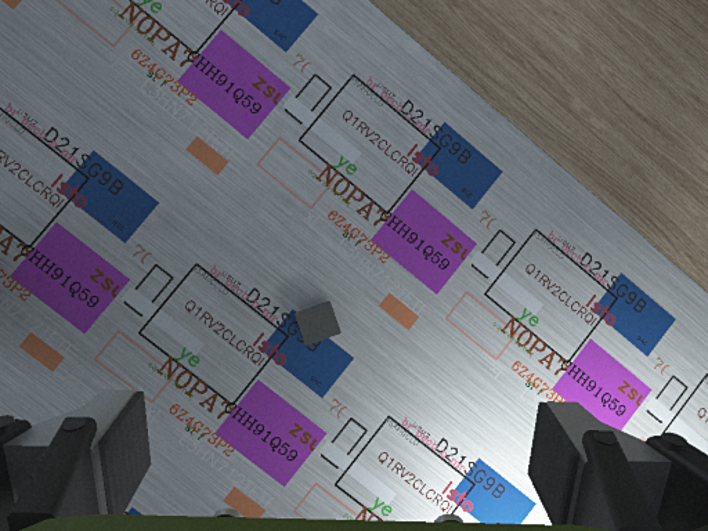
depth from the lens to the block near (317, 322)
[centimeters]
42.7cm
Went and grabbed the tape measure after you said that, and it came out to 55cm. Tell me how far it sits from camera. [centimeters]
55cm
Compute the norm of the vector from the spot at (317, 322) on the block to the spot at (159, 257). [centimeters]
19.1cm
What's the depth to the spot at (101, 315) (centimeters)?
56.1cm
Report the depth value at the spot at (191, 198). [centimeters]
57cm
